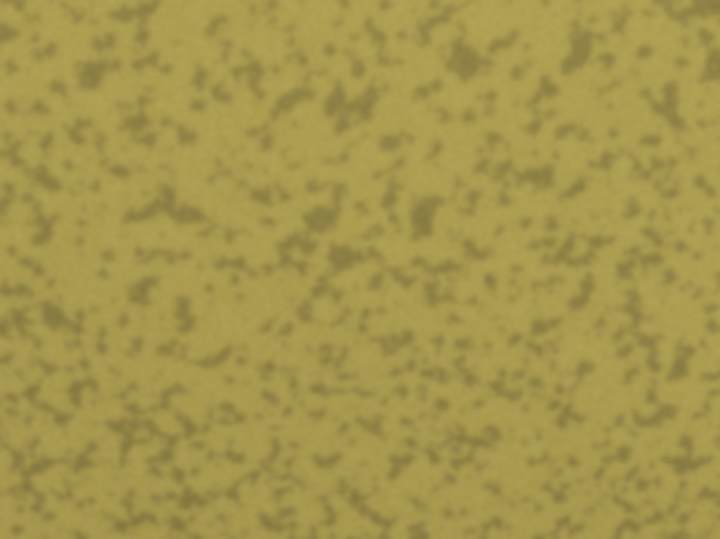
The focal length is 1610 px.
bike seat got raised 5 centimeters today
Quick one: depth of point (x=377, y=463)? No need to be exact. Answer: Point (x=377, y=463) sits 12 centimeters from the camera.
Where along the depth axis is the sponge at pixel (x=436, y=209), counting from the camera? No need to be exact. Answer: The distance between the lens and the sponge at pixel (x=436, y=209) is 11 centimeters.
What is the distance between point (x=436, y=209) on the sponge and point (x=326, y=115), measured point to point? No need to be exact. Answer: The vector from point (x=436, y=209) on the sponge to point (x=326, y=115) has a length of 1 centimeter.
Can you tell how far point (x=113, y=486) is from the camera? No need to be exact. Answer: The distance from the camera to point (x=113, y=486) is 12 centimeters.
